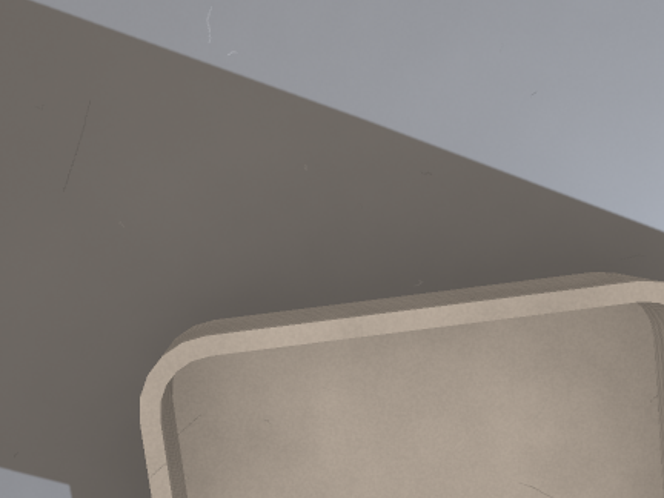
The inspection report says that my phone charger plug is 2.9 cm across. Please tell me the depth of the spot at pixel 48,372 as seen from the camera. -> It's roughly 18.1 cm from the lens.
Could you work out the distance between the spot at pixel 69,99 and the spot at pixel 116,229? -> The distance is about 3.3 cm.
